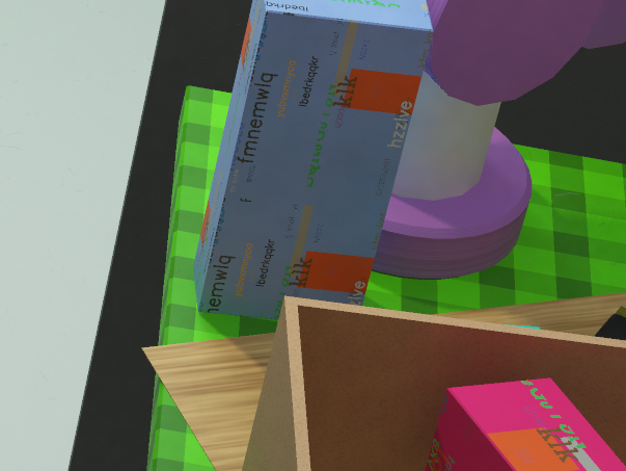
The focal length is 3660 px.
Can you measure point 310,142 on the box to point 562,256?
I'd say 0.23 m.
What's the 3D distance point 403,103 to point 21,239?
1.21 m or so.
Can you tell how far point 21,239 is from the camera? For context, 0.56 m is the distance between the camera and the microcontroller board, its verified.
Roughly 3.04 m from the viewpoint.
